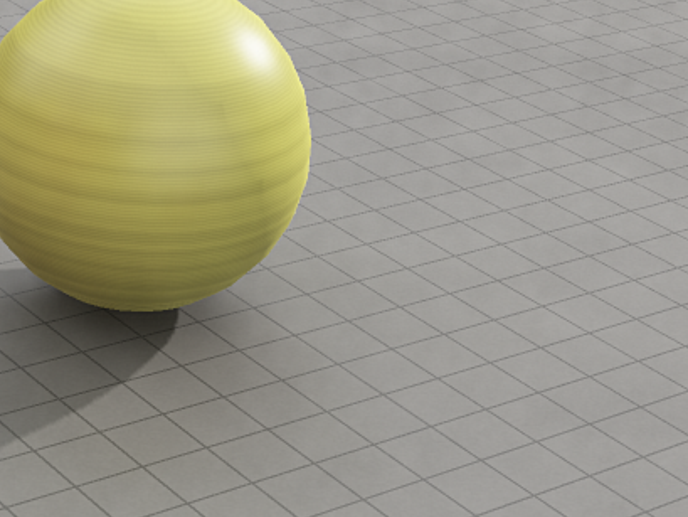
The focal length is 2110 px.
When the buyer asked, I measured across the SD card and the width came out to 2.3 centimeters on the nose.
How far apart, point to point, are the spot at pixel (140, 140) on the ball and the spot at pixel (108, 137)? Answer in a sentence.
The distance from the spot at pixel (140, 140) on the ball to the spot at pixel (108, 137) is 0.5 centimeters.

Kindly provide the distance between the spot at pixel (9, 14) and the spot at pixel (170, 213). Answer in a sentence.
From the spot at pixel (9, 14) to the spot at pixel (170, 213) it is 18 centimeters.

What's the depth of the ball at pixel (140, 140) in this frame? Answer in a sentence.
The camera depth at the ball at pixel (140, 140) is 32.2 centimeters.

